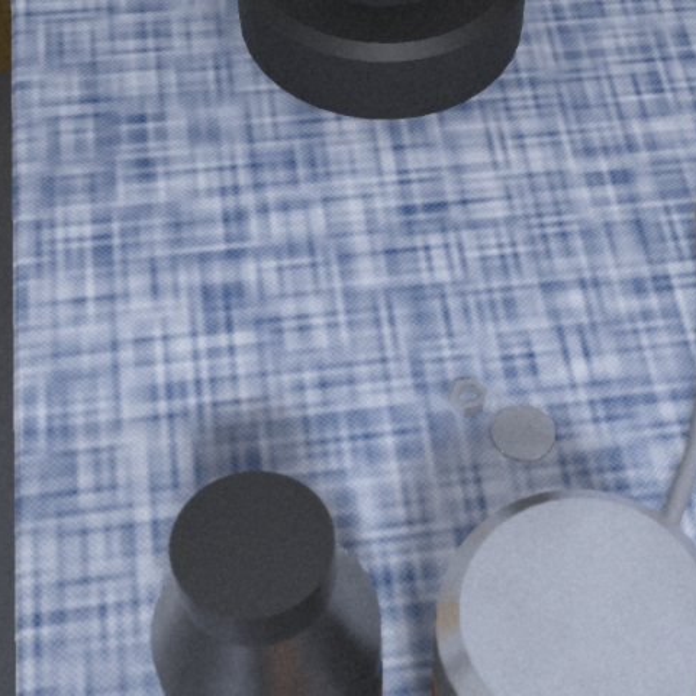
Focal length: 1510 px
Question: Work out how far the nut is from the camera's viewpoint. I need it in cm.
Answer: 44.6 cm

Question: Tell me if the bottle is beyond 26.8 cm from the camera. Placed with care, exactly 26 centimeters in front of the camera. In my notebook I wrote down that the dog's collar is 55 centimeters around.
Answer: no

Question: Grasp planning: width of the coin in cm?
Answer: 1.7 cm

